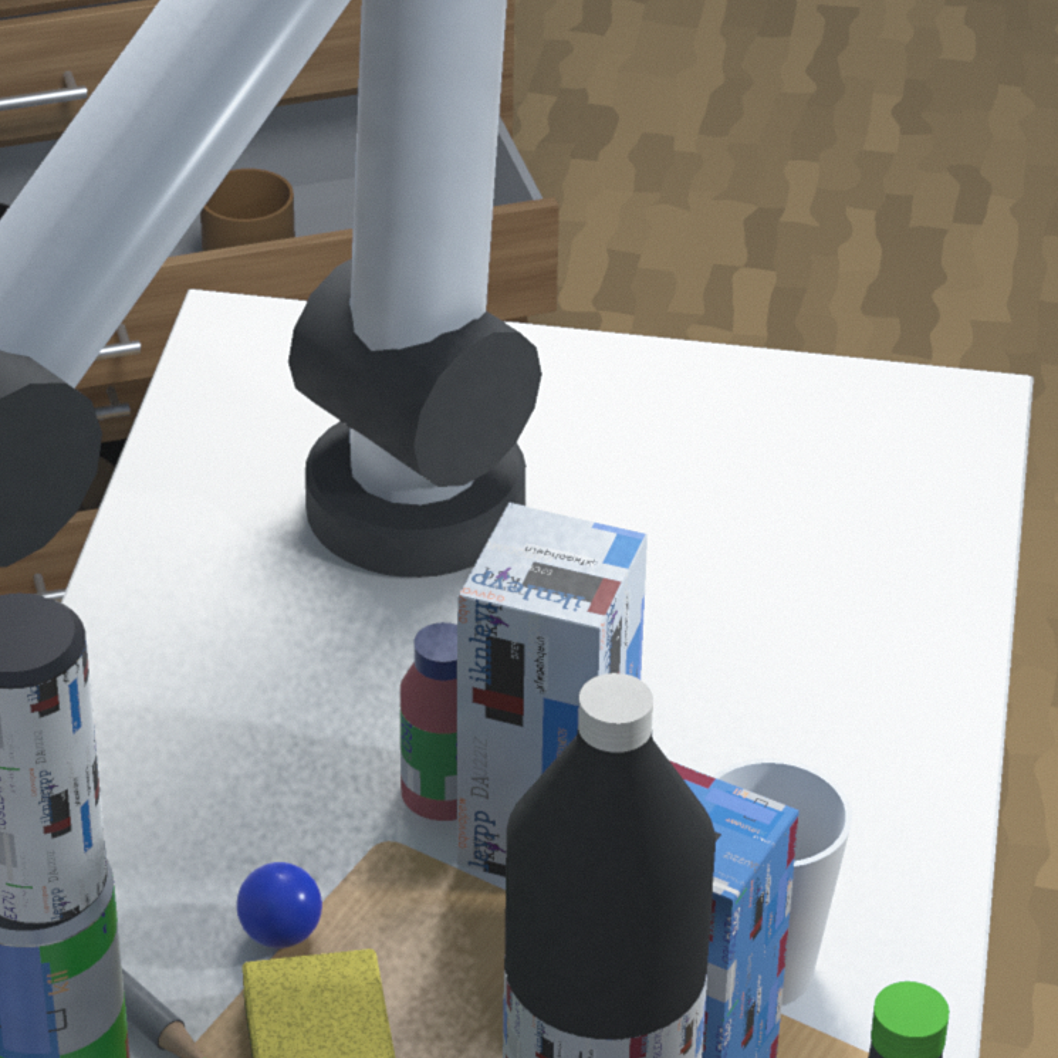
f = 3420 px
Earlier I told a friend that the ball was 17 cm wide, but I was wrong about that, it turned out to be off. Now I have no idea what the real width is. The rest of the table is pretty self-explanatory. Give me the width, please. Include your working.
Depth ~ 168.7 cm
Edge pixels: (236, 905), (321, 905)
Apparent size = 321 - 236 = 85 px
Actual size = depth * apparent size / focal length = 168.7 * 85 / 3420 = 4.2 cm
